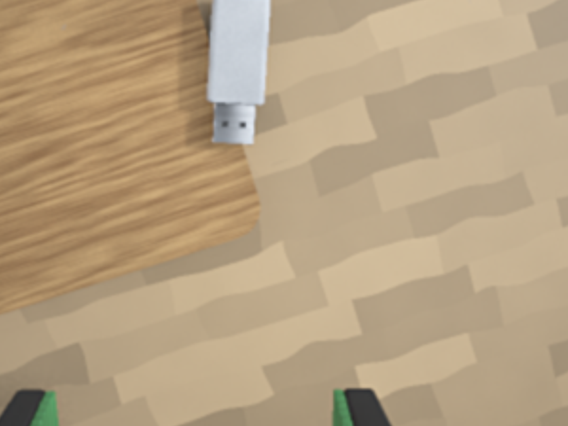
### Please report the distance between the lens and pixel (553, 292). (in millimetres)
208 millimeters

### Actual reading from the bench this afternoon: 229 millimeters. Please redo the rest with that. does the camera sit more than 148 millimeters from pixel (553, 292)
Yes

